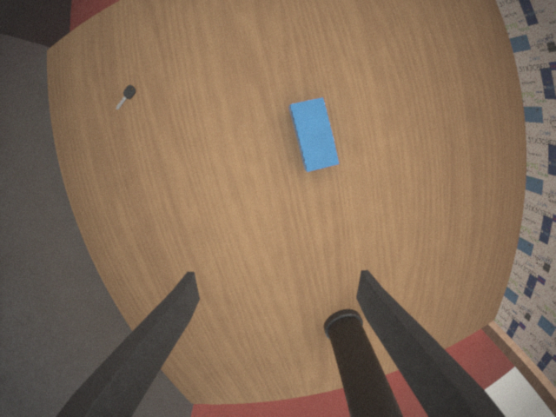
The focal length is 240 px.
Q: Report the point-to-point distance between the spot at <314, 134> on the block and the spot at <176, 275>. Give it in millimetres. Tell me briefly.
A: About 368 millimetres apart.
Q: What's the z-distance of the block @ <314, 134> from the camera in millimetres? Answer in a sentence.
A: It's about 345 millimetres away.
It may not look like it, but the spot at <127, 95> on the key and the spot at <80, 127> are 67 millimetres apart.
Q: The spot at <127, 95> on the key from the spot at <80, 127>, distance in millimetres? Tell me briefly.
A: From what you told me, 67 millimetres.
